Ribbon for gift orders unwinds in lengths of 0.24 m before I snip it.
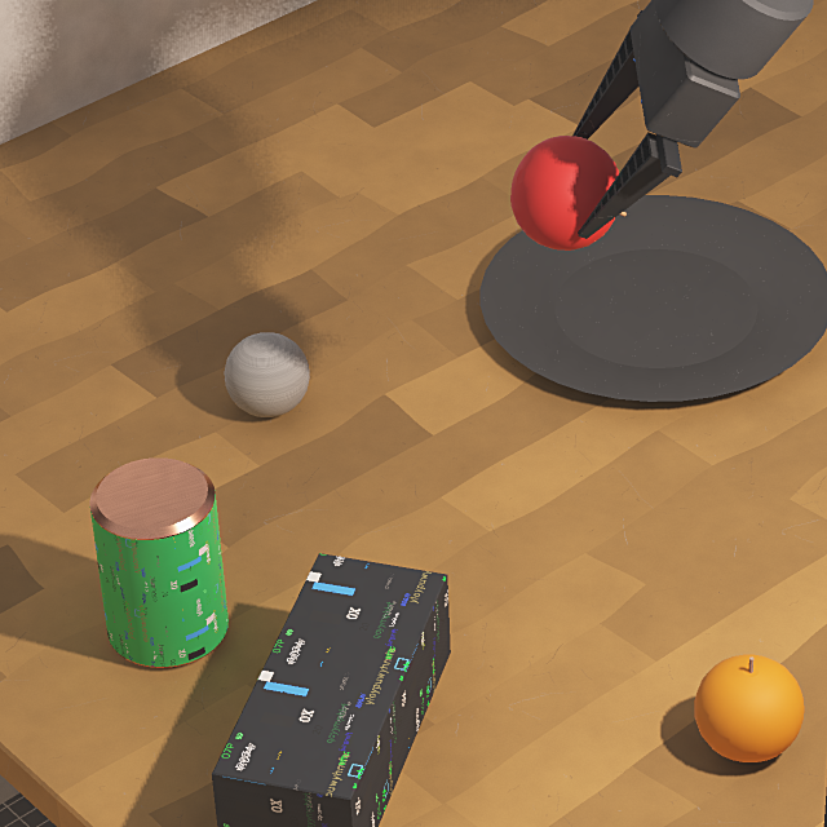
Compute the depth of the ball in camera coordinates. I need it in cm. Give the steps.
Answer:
True size ≈ 5.5 cm
Opposite edges: (225, 374), (309, 374)
Size in pixels = 309 - 225 = 84 px
Focal length ≈ 2900 px
Distance from the camera = focal length · true size / size in pixels = 2900 · 5.5 / 84 = 189.9 cm
